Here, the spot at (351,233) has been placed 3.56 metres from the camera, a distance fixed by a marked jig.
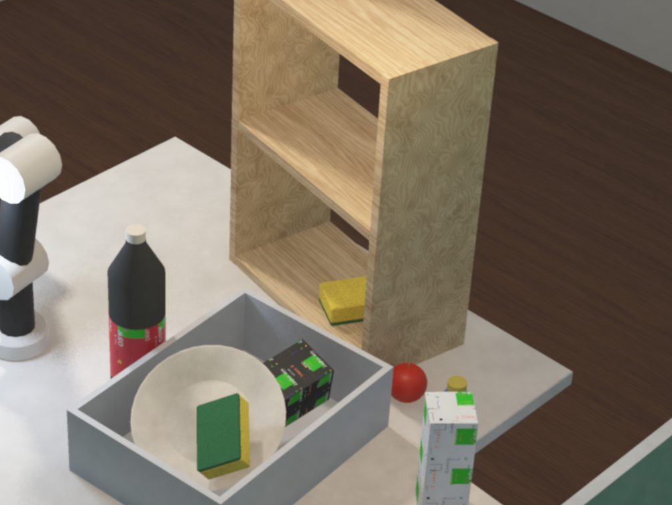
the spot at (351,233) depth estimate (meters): 3.56
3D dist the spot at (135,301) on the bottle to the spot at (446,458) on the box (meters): 0.41
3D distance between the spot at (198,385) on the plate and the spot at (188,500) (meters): 0.17
